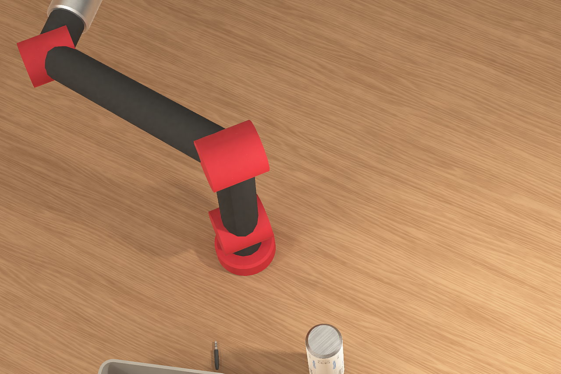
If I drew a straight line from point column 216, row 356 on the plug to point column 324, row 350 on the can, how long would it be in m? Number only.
0.22
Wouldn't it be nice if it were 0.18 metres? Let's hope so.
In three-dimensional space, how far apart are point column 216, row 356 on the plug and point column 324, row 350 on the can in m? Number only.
0.22
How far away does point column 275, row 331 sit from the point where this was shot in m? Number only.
1.9
